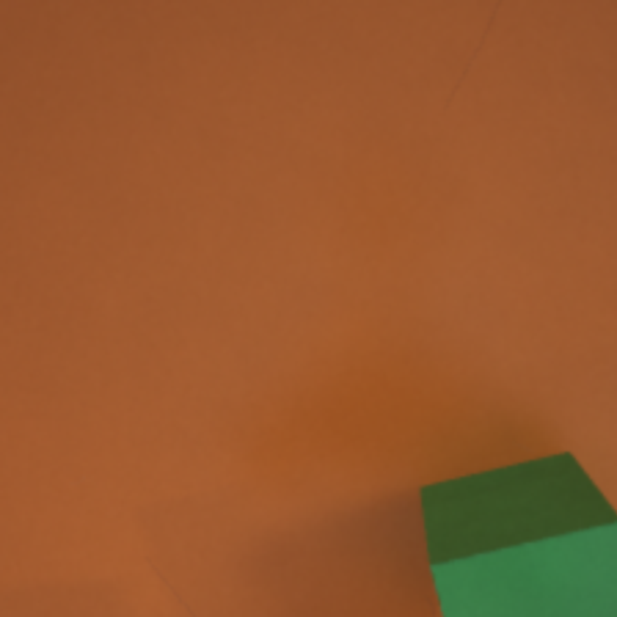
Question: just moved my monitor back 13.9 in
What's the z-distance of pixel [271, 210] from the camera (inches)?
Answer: 7.4 in

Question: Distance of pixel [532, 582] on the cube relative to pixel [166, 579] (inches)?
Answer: 4.9 in

